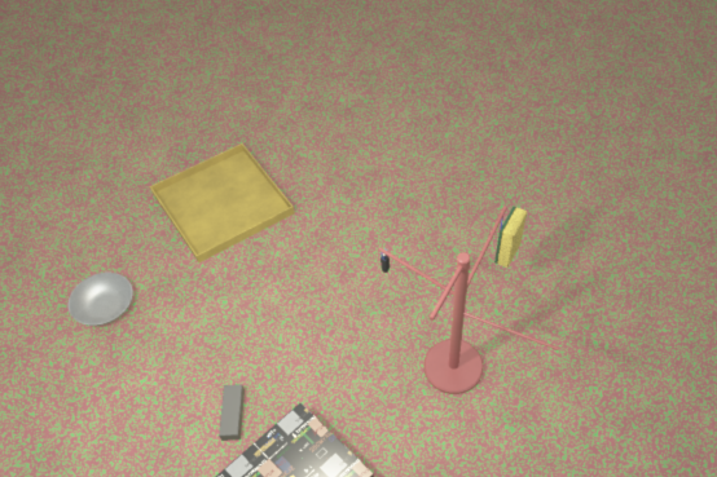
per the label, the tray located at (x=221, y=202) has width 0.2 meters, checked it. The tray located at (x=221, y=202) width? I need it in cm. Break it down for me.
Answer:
Actual size = 20.0 cm (from the question)
Answer: 20.0 cm
